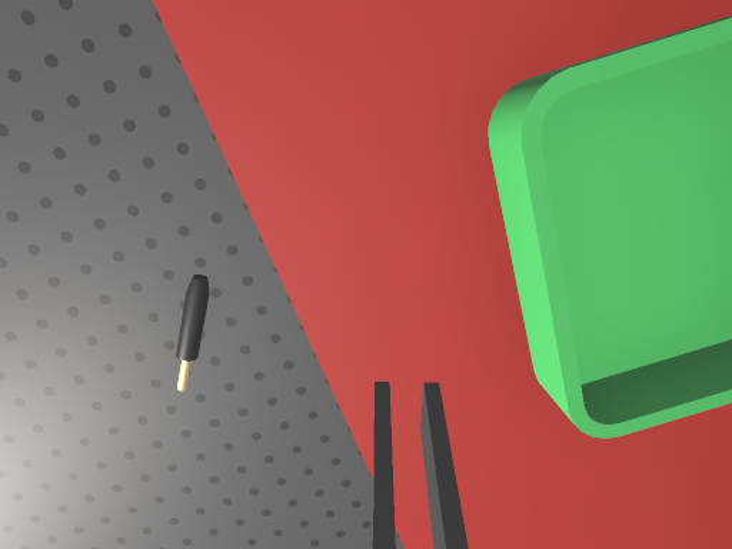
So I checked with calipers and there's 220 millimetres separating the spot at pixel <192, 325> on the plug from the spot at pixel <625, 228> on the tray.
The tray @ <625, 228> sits 231 millimetres from the camera.
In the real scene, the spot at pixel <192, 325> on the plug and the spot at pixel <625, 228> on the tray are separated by 220 millimetres, point to point.
